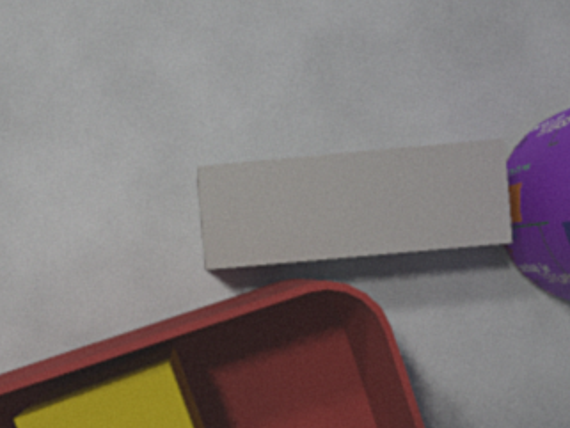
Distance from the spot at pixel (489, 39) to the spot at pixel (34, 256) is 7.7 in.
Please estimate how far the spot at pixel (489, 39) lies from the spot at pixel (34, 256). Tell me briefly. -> No need to estimate: it's 7.7 in.
